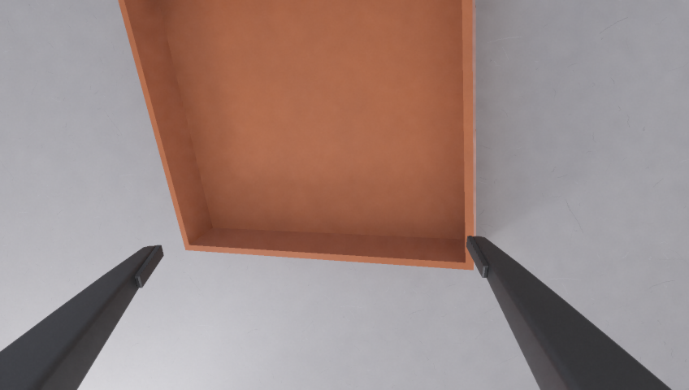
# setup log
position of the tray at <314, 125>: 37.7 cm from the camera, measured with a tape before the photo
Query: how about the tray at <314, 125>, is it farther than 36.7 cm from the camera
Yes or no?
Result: Yes.
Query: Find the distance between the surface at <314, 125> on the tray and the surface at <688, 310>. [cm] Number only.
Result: 33.8
